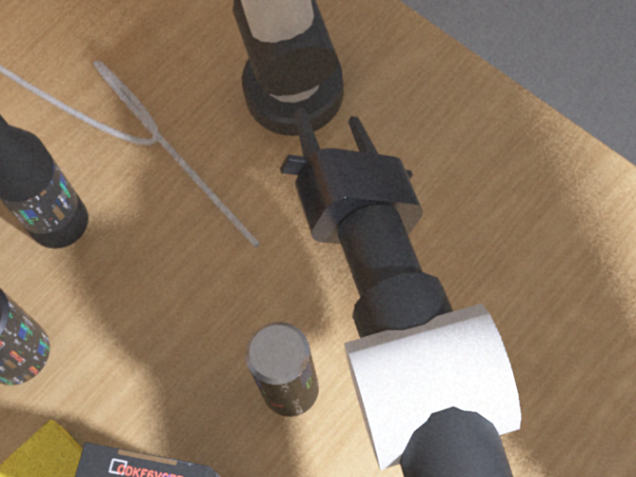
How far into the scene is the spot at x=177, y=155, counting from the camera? Depth: 1067 mm.
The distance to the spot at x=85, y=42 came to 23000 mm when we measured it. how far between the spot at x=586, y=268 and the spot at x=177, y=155 423 mm or so.
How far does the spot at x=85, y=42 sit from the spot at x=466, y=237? Around 457 mm, point to point.
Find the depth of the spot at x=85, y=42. That 23000 mm doesn't fit this picture. I'd estimate 1130 mm.
